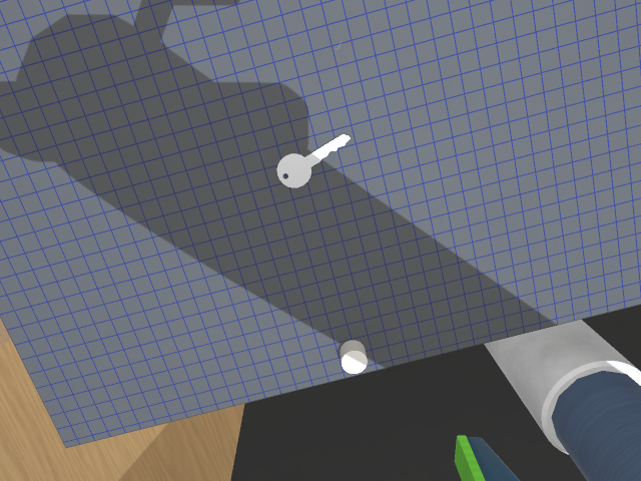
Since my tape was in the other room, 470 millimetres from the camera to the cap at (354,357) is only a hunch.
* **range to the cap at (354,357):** 396 millimetres.
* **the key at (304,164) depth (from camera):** 366 millimetres.
